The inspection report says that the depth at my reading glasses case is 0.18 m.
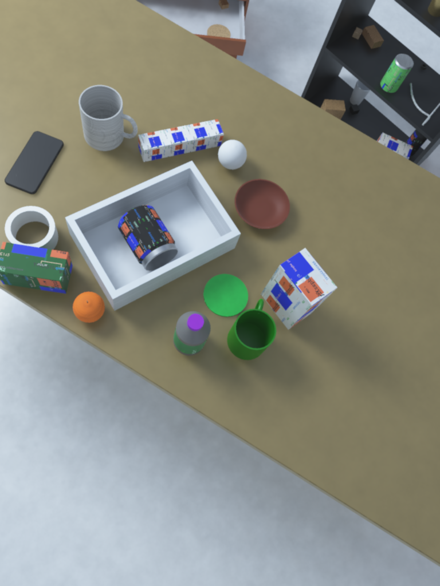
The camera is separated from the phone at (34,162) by 1.16 m.
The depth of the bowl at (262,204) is 1.22 m.
